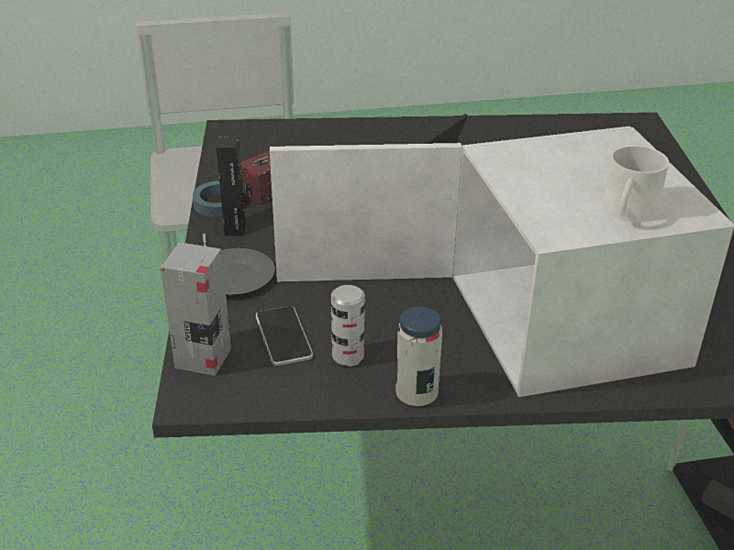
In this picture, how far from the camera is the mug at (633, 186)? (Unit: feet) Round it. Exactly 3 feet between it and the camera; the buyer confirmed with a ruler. 3
